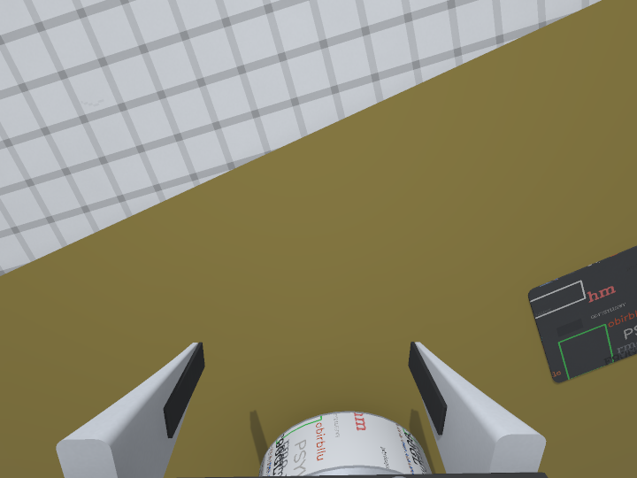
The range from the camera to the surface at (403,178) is 0.122 m.
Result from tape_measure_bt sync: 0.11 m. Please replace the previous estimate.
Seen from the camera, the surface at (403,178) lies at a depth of 0.11 m.
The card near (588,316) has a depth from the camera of 0.128 m.
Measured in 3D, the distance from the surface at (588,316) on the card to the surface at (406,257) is 0.08 m.
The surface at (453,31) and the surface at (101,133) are 0.116 m apart.
